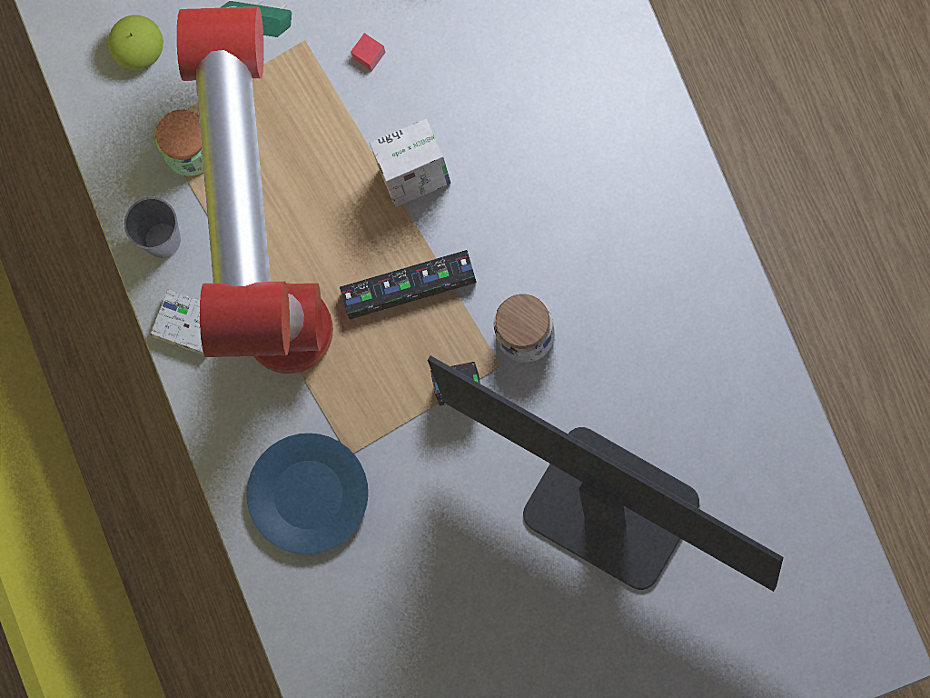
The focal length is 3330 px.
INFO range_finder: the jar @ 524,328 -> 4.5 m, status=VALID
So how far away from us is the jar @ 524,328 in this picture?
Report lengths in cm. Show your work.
Distance ≈ 450.0 cm (from the question)
Answer: 450.0 cm
